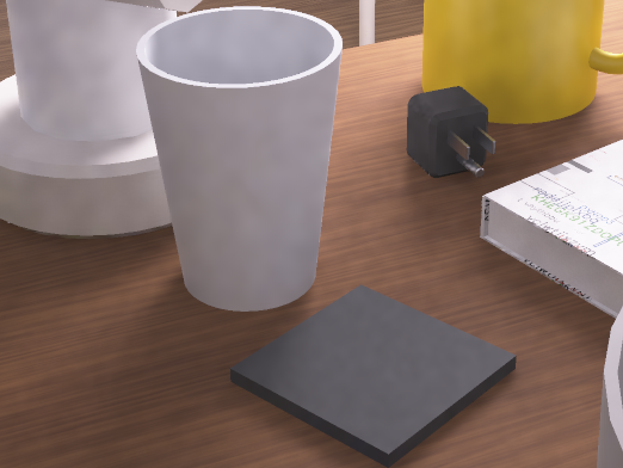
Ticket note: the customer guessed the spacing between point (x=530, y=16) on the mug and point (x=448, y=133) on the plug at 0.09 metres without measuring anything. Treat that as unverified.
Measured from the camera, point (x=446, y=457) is 0.47 metres away.
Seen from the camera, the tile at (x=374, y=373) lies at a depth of 0.5 metres.
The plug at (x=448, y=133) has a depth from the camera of 0.62 metres.
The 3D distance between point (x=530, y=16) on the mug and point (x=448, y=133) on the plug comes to 0.08 metres.
